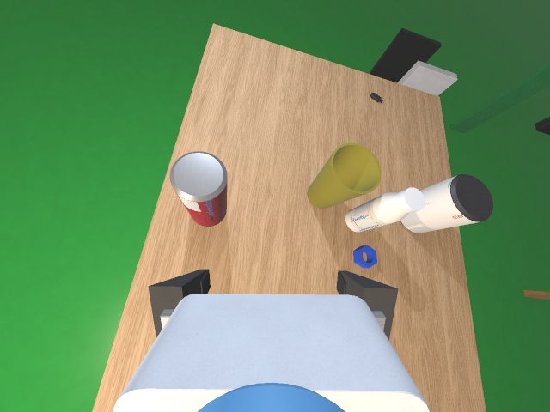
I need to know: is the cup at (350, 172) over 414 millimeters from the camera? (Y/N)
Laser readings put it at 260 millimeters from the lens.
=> N
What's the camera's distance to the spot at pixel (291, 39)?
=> 1424 millimeters
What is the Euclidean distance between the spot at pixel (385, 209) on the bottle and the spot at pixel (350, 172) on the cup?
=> 62 millimeters
